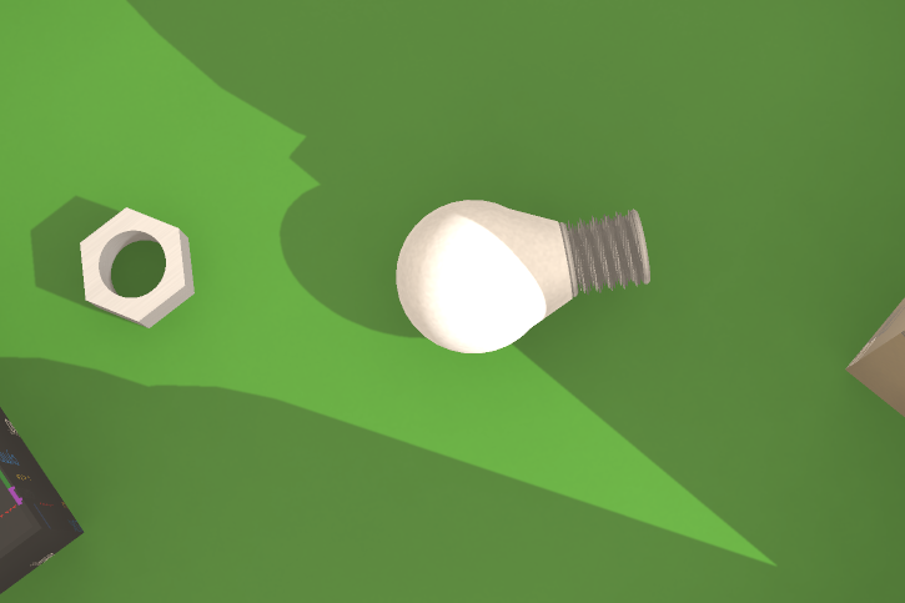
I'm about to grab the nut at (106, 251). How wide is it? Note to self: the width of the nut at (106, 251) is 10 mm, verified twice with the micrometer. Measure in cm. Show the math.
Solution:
Real size ≈ 1.0 cm, as given
So the width is 1.0 cm.
